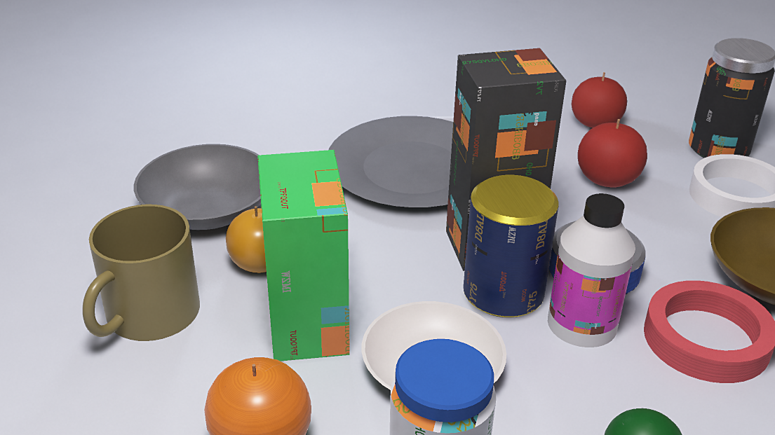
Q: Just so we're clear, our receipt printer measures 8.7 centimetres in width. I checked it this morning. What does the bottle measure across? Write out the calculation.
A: Depth ~ 72.6 cm
Opposite edges: (556, 263), (629, 276)
Apparent size = sqrt((629 - 556)**2 + (276 - 263)**2) = 74 px
Focal length ~ 880 px
True size = depth * apparent size / focal length = 72.6 * 74 / 880 = 6.1 cm
